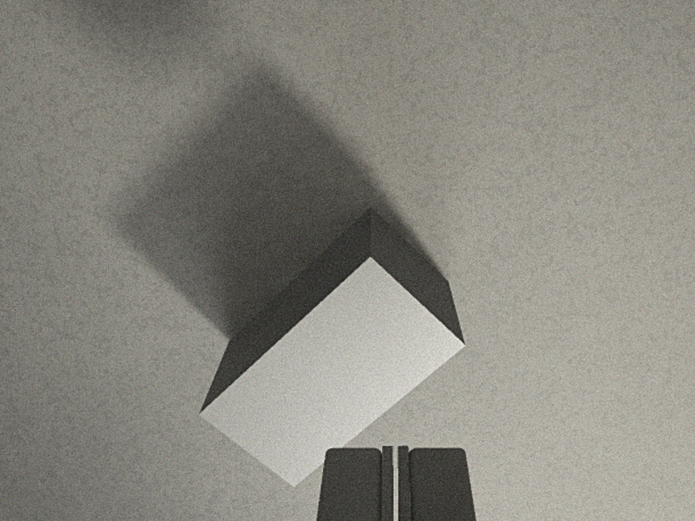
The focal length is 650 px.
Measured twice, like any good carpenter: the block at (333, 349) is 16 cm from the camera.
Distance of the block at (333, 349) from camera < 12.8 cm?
no
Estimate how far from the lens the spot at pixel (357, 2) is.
about 16.5 cm
